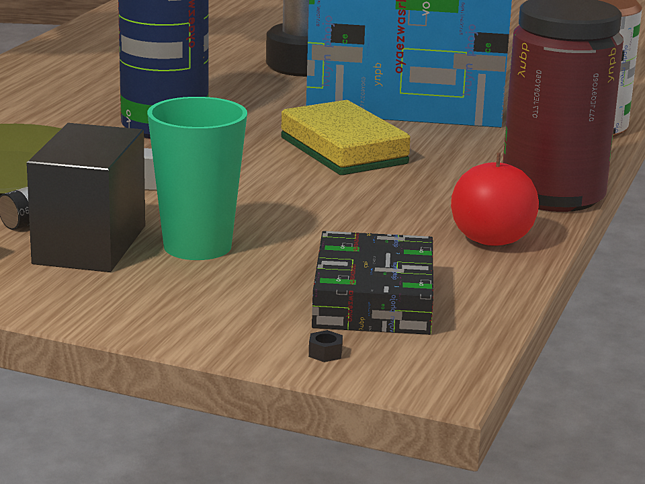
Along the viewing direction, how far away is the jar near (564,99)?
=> 109.4 cm
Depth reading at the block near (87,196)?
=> 99.2 cm
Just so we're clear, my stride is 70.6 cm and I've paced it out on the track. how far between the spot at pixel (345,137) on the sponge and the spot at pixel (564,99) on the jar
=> 18.5 cm
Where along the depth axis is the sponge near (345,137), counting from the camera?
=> 119.6 cm
